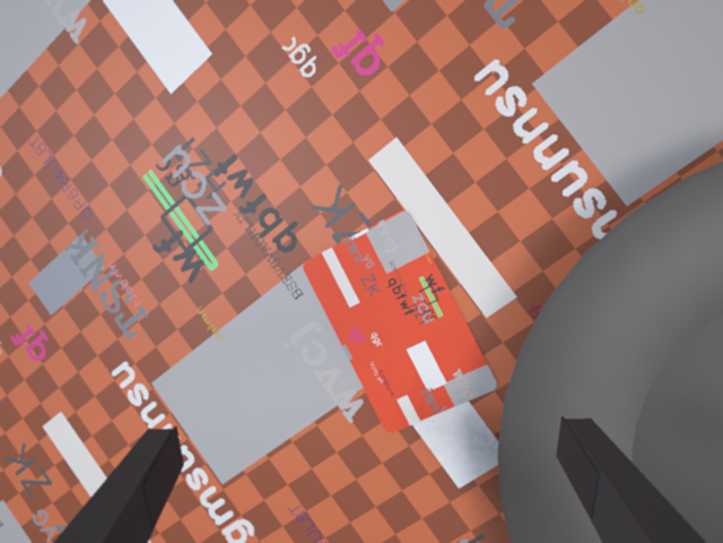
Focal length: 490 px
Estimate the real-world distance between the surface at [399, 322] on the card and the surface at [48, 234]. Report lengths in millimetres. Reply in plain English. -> The 3D distance between the surface at [399, 322] on the card and the surface at [48, 234] comes to 183 millimetres.
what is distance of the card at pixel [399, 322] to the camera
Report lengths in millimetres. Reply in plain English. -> Relative to the camera, the card at pixel [399, 322] sits at a depth of 214 millimetres.
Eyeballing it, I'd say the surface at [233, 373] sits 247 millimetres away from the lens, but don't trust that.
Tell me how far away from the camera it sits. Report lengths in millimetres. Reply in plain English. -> The distance from the camera to the surface at [233, 373] is 234 millimetres.
